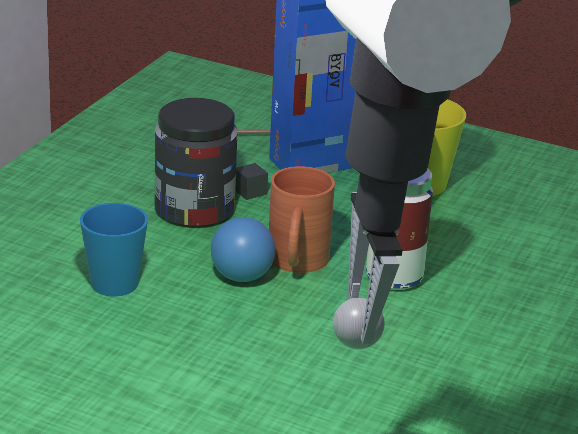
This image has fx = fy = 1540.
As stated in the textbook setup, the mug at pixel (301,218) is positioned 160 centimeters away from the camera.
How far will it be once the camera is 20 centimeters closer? Going by the figure you gave, it's 140 centimeters.
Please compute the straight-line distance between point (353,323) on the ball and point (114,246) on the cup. Straight line: 35.5 centimeters.
